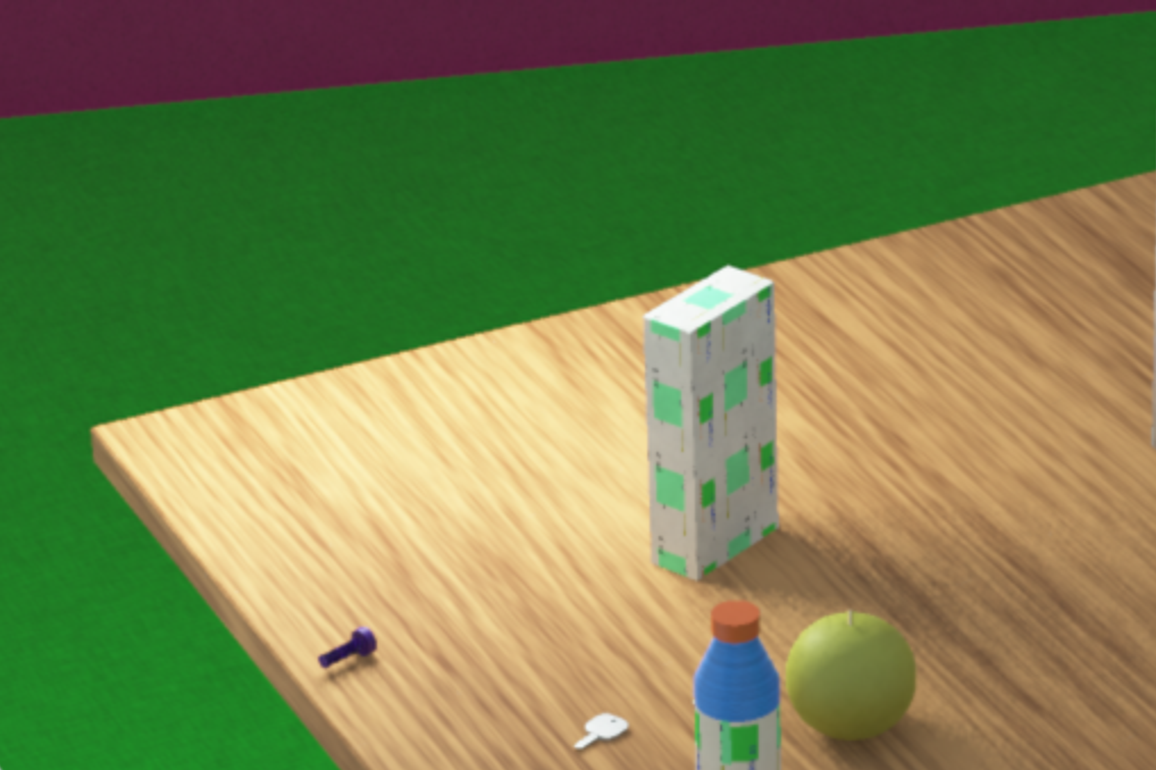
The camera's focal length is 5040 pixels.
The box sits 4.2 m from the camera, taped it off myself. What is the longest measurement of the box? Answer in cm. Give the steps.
Depth ≈ 420.0 cm (from the question)
Edge pixels: (707, 281), (716, 567)
Size in the image = √((716 - 707)² + (567 - 281)²) = 286 px
Physical size = depth · size in the image / focal length = 420.0 · 286 / 5040 = 23.8 cm
